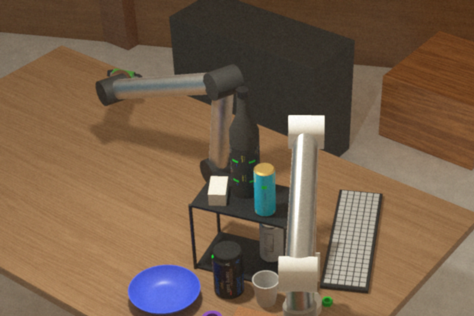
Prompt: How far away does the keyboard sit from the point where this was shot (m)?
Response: 2.67

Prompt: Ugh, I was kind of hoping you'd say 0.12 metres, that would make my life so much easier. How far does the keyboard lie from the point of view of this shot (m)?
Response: 2.67

